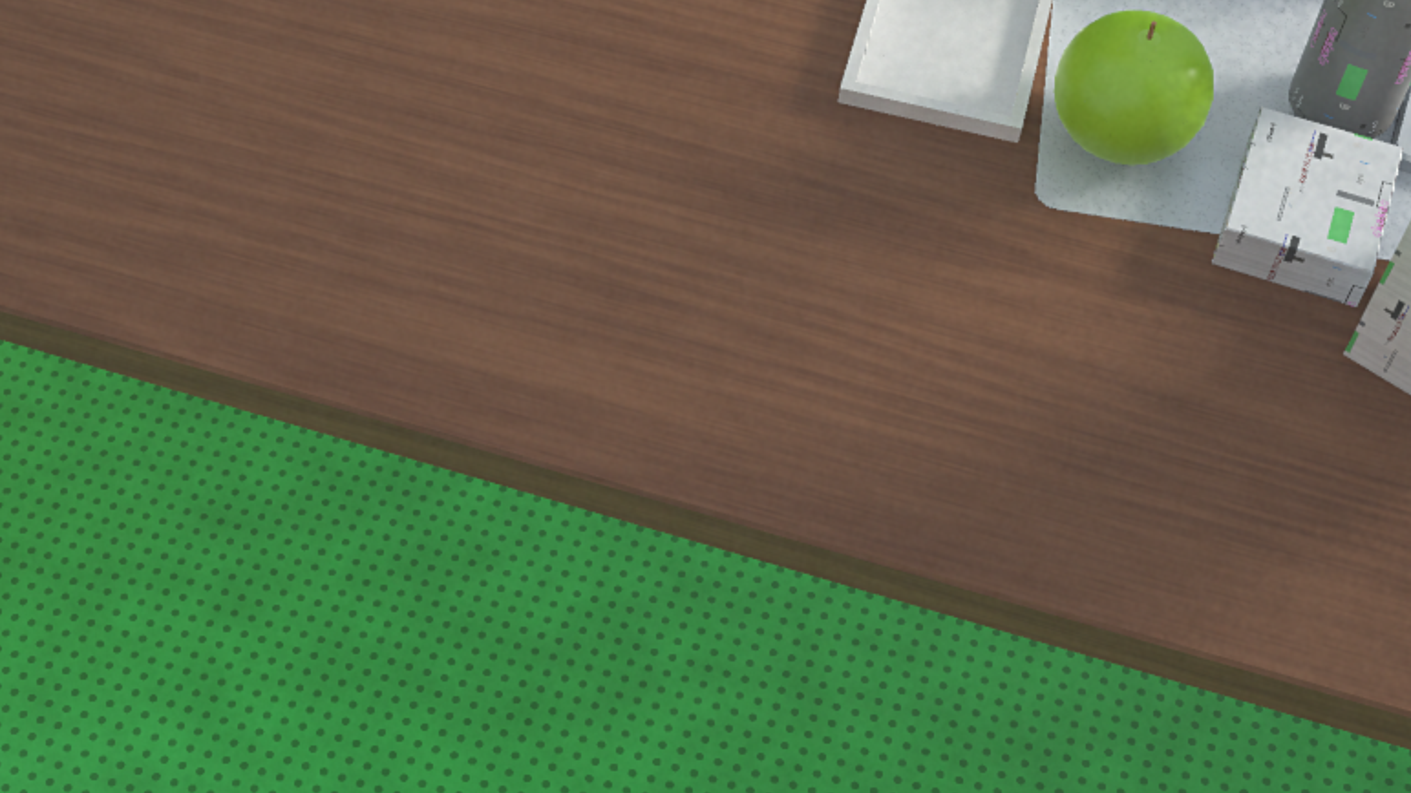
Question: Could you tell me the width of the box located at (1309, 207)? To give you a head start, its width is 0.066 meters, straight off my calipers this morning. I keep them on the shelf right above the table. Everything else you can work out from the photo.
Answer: 0.066 meters

